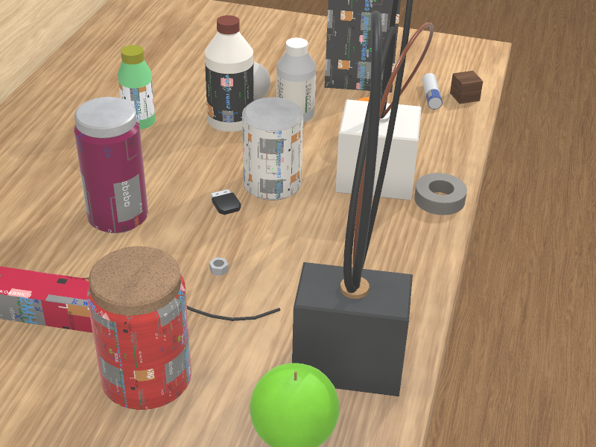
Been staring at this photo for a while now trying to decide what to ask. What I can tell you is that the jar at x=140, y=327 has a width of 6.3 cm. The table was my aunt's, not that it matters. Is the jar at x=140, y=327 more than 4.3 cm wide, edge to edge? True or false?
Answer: true
